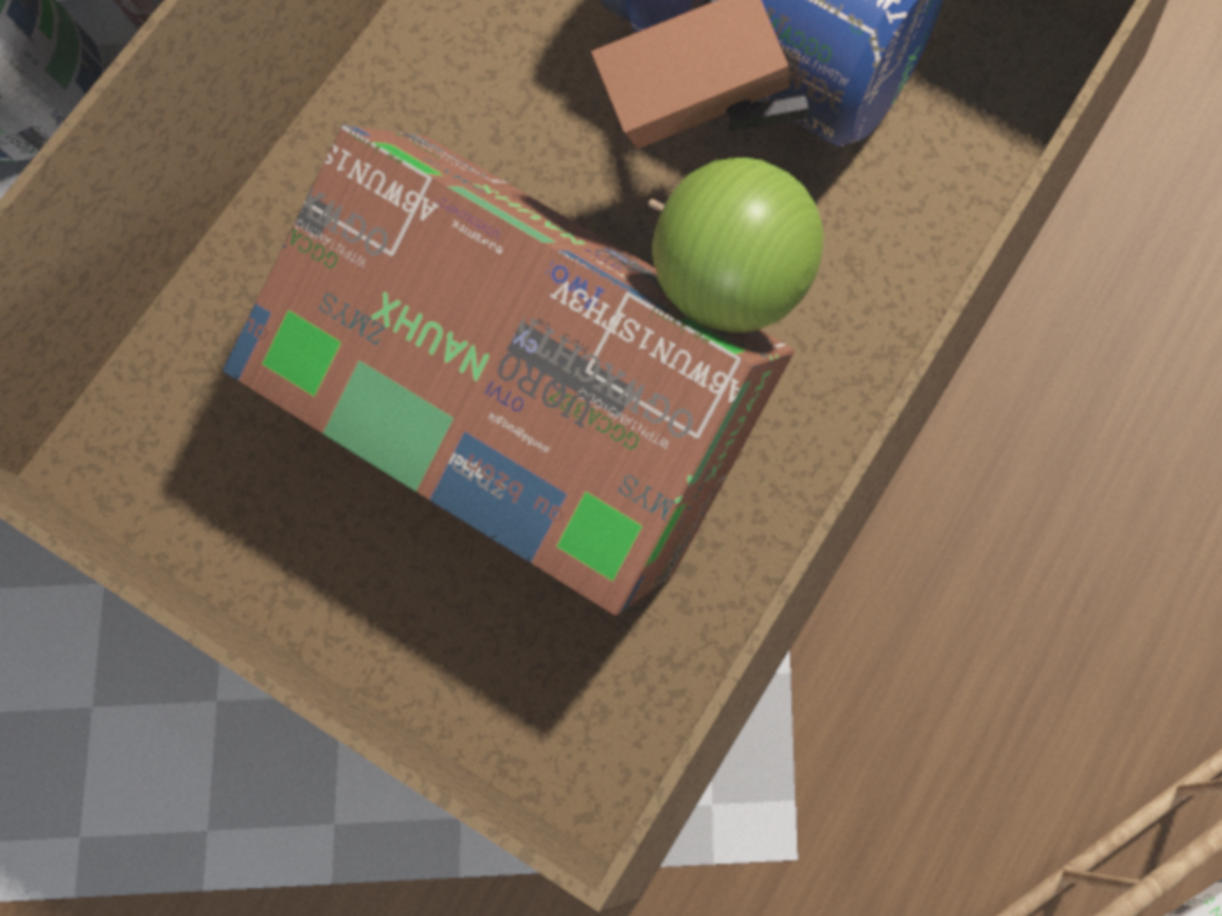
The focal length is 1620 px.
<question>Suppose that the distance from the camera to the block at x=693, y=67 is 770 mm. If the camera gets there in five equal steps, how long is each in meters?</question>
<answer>0.154 m</answer>
